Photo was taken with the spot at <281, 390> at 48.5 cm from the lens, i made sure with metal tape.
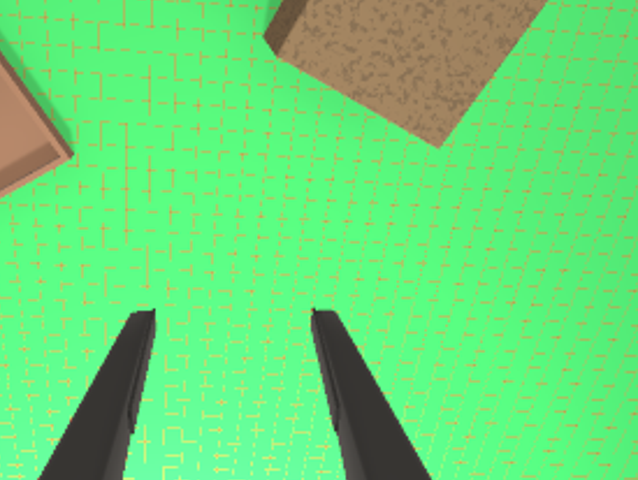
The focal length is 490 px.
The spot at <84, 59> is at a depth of 30.6 cm.
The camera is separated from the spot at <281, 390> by 48.5 cm.
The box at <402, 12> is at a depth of 24.7 cm.
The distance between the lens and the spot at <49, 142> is 32.6 cm.
